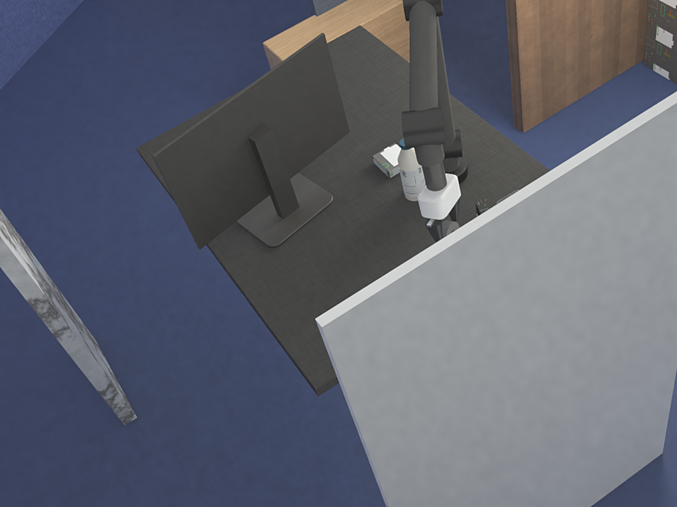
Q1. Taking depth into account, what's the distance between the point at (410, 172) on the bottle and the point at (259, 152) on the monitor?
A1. ~37 cm

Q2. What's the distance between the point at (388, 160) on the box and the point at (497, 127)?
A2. ~137 cm

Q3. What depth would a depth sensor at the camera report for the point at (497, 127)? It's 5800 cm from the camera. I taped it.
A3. 5800 cm can't be right. It looks like about 348 cm.

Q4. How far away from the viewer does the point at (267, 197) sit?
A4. ~227 cm

